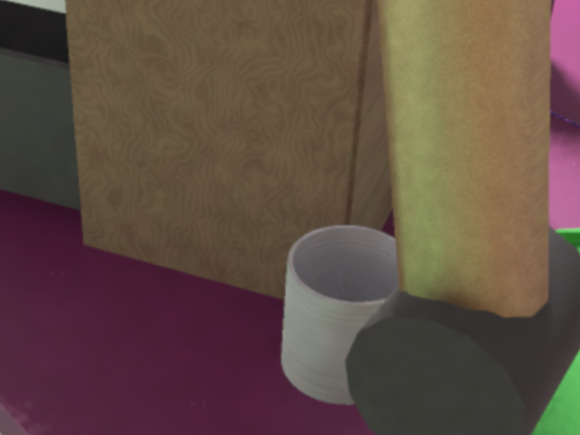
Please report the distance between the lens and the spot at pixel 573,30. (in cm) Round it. 114 cm
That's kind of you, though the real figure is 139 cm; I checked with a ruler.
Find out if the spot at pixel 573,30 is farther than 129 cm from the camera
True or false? True
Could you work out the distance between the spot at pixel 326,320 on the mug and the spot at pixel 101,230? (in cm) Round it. 27 cm
